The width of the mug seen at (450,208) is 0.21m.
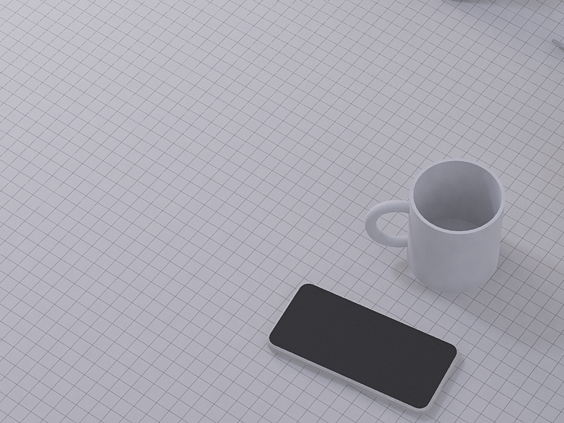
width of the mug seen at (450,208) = 0.21m.
